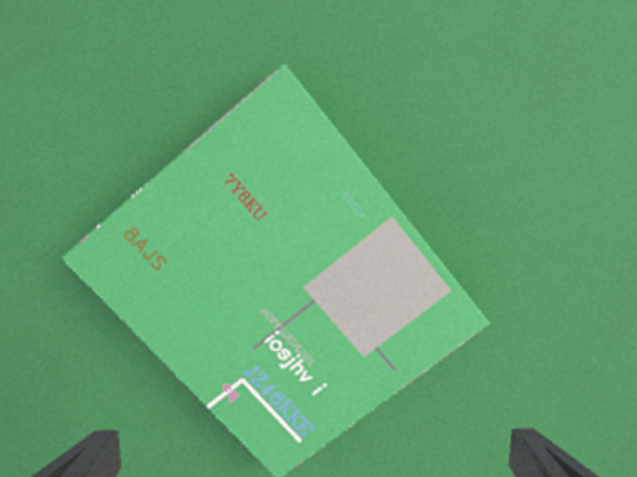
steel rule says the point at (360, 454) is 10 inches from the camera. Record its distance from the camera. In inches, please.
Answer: 10 inches.
